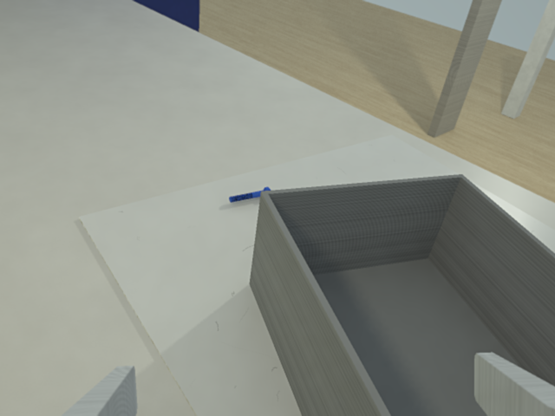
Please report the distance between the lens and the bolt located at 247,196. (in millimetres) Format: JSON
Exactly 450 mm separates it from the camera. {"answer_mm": 450}
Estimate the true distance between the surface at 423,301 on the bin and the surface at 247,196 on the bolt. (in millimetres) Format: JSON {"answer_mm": 181}
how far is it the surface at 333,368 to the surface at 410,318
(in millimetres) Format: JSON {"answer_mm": 138}
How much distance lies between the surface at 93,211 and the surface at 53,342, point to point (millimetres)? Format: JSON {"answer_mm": 141}
